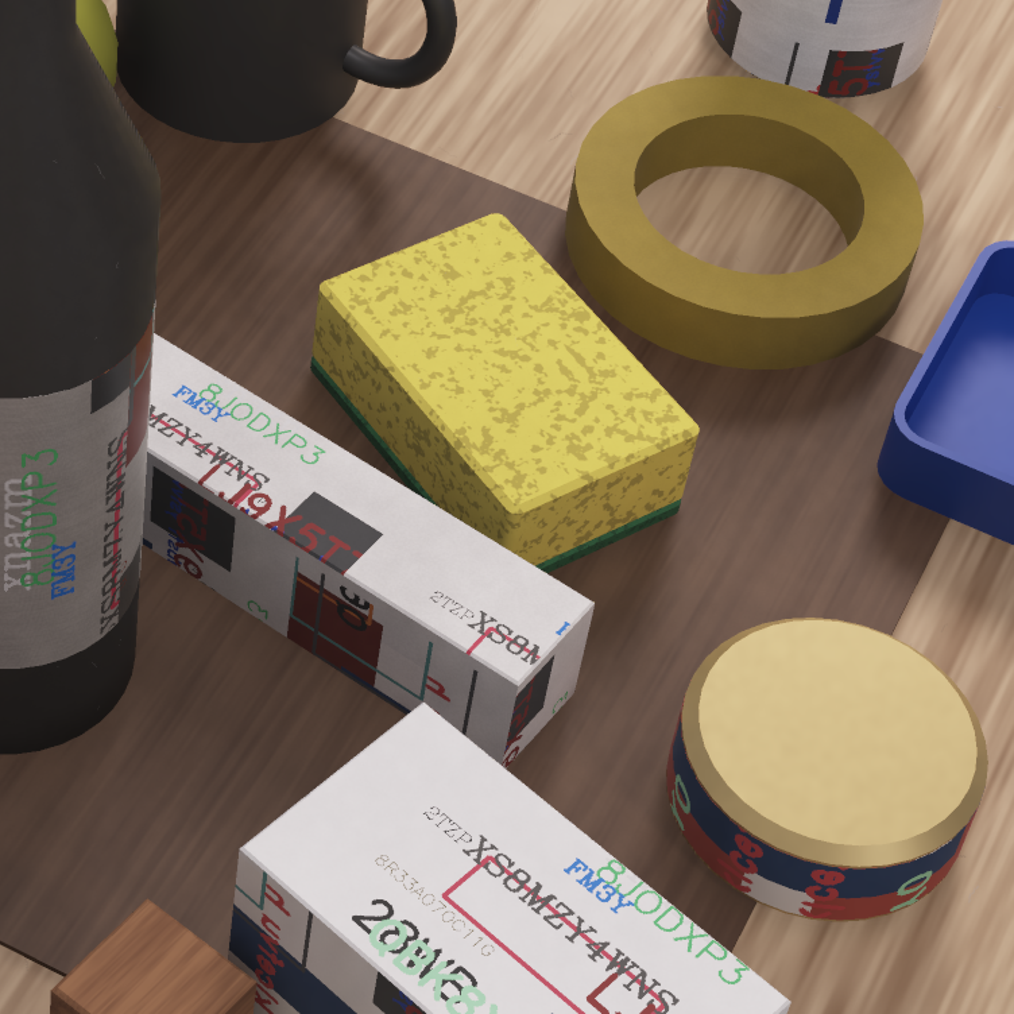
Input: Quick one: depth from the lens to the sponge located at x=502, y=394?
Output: about 923 mm
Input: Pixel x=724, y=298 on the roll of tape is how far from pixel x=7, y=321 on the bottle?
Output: about 317 mm
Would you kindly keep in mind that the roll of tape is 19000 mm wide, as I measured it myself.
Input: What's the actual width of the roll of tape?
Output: That 19000 mm doesn't fit this picture. I'd estimate 112 mm.
